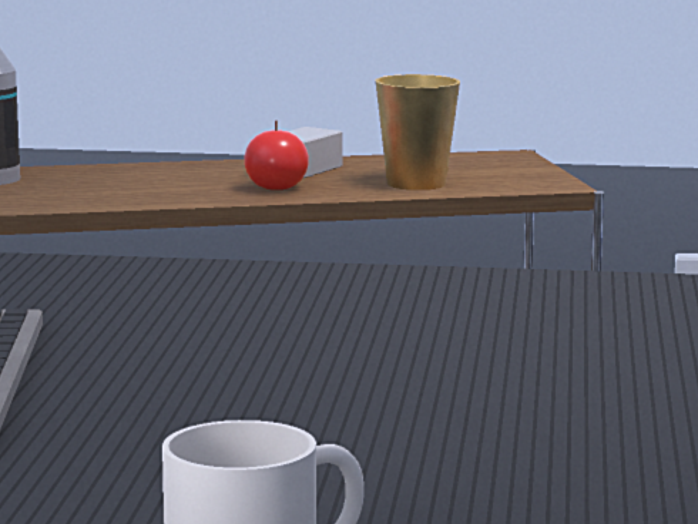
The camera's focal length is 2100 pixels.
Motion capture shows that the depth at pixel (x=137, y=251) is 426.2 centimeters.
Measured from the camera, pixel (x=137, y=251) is 426.2 centimeters away.
